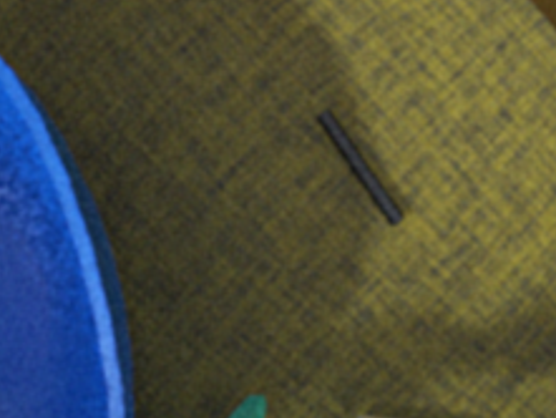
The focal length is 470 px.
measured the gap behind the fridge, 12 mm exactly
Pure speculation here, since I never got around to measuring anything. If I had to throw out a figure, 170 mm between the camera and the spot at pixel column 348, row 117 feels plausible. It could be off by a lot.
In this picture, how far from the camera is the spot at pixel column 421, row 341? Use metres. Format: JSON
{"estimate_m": 0.135}
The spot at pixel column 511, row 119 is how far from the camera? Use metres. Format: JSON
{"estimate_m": 0.132}
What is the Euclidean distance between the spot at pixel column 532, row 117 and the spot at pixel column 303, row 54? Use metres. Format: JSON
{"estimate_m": 0.075}
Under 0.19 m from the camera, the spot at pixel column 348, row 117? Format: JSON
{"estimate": true}
